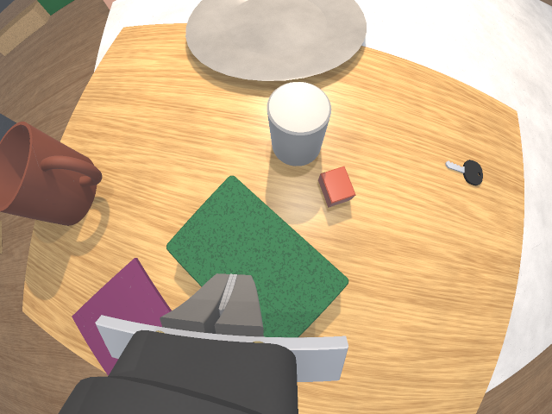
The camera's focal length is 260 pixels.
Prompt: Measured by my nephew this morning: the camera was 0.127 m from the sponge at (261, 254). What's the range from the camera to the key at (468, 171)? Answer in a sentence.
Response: In camera coordinates, the key at (468, 171) has a depth of 0.15 m.

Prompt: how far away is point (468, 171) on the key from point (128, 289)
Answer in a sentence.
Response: The vector from point (468, 171) on the key to point (128, 289) has a length of 0.241 m.

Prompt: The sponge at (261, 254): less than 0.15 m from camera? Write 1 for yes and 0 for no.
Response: 1

